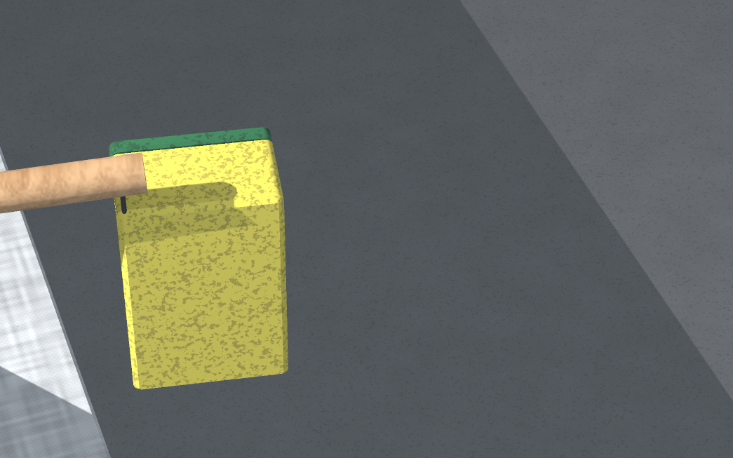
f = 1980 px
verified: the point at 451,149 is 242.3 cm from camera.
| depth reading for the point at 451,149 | 242.3 cm |
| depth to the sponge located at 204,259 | 68.1 cm |
